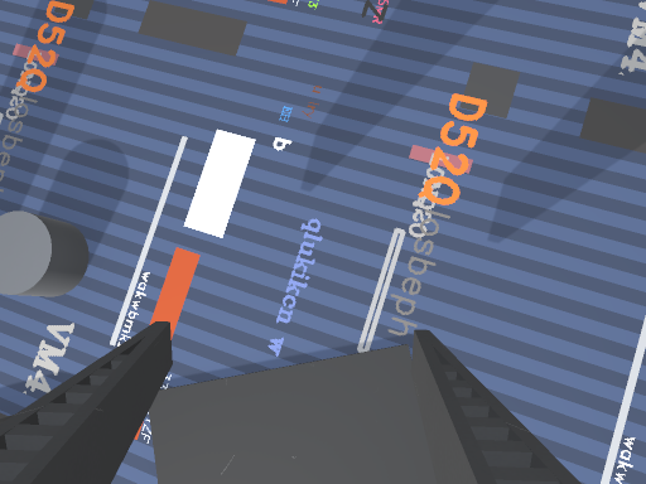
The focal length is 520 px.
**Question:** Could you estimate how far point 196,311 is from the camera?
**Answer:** Roughly 19.1 cm.

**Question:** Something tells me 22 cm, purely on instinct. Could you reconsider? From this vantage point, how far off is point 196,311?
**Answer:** Roughly 19.1 cm.

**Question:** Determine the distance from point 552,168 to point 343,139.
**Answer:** Roughly 7.2 cm.

